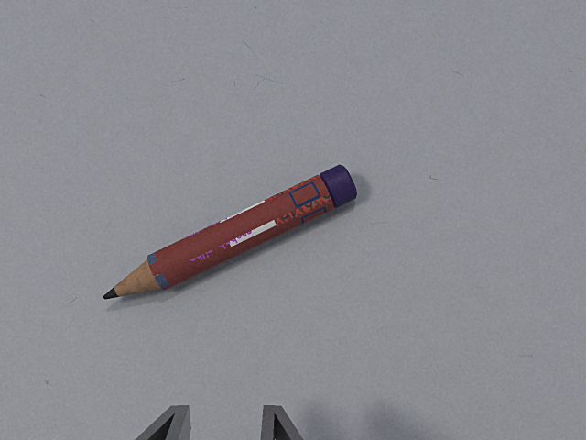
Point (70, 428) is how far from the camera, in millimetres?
Looks like 177 mm.
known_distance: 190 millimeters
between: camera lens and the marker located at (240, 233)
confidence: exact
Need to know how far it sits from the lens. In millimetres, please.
No need to estimate: it's 190 mm.
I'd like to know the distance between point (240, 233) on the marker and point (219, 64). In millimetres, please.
I get 106 mm.
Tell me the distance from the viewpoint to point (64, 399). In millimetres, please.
The depth is 186 mm.
